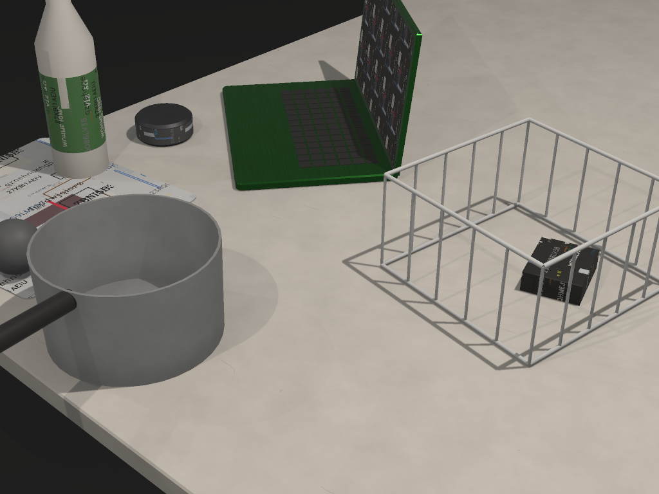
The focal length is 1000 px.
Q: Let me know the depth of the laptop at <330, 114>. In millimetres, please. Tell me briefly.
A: About 1547 millimetres.
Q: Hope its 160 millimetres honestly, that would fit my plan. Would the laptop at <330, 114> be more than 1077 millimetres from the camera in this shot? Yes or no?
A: yes
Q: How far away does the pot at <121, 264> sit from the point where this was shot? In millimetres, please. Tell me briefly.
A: 1171 millimetres or so.
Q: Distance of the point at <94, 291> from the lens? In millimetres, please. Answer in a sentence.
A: The camera is 1162 millimetres from the point at <94, 291>.
